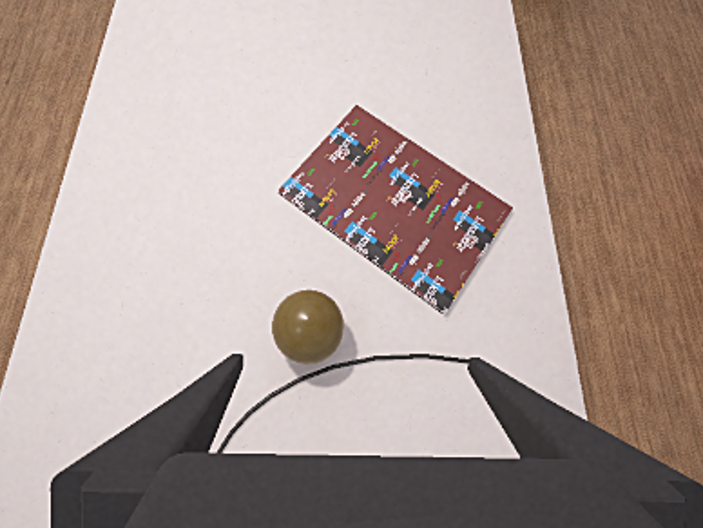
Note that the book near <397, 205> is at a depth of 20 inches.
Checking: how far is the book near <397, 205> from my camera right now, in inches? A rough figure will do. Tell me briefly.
The camera is 20 inches from the book near <397, 205>.
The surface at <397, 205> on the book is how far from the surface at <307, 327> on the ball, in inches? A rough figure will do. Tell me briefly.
7 inches
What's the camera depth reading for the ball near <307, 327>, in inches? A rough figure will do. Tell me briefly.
That's 16 inches.
